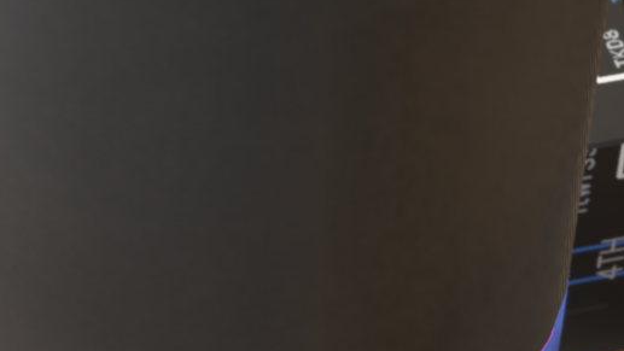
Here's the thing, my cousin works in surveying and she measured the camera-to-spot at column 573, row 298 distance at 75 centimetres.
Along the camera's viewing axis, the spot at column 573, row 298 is 75 centimetres out.
